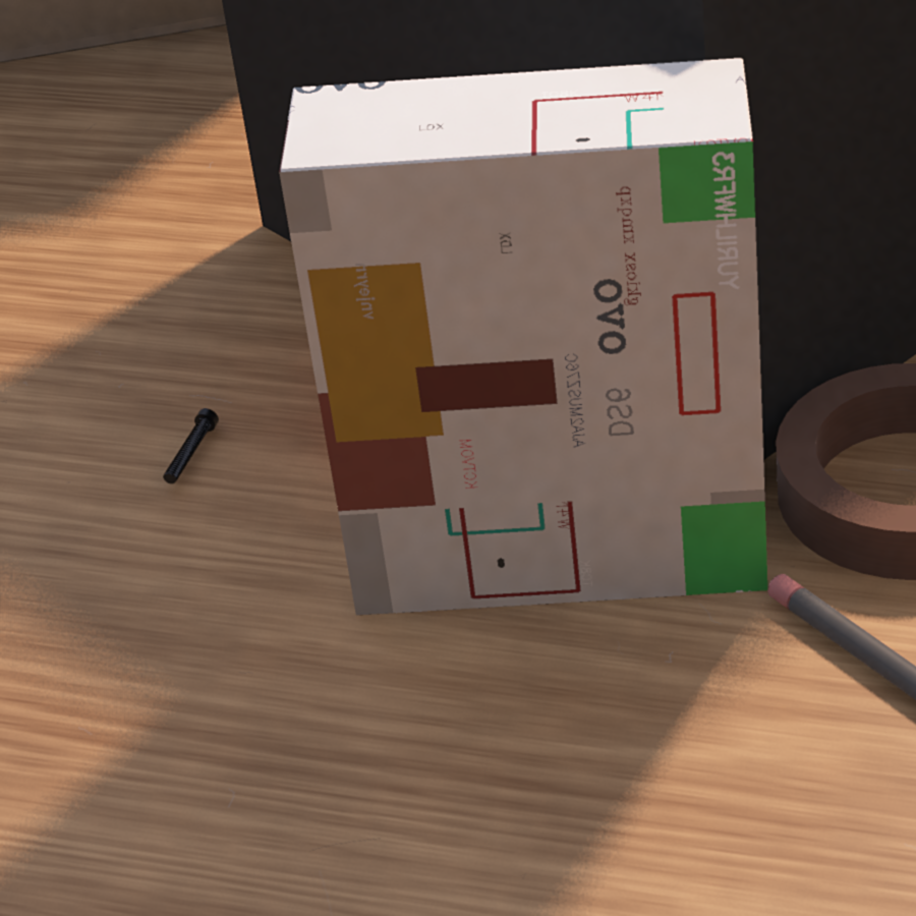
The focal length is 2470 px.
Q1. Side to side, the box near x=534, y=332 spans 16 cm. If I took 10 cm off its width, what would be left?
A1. 6 cm.

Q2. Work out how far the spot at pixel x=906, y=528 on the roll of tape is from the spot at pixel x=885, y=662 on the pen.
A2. ~6 cm.

